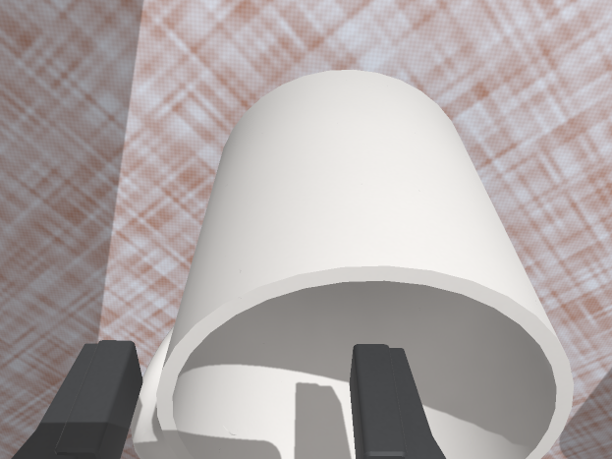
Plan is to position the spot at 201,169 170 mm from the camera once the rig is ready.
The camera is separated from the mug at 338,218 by 94 mm.
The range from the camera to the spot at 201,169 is 171 mm.
